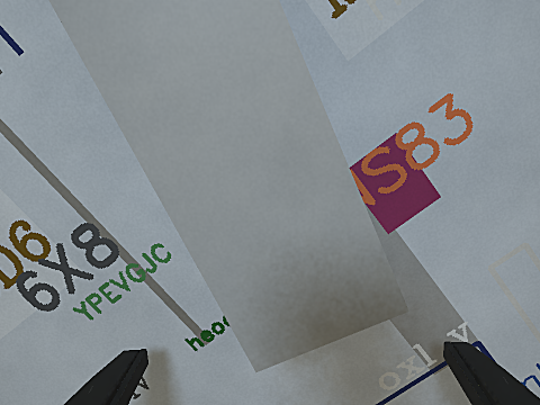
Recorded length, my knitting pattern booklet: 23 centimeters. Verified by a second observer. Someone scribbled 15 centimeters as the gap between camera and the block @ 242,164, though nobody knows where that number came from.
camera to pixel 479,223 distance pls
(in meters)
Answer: 0.125 meters
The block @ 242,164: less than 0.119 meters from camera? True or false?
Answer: true
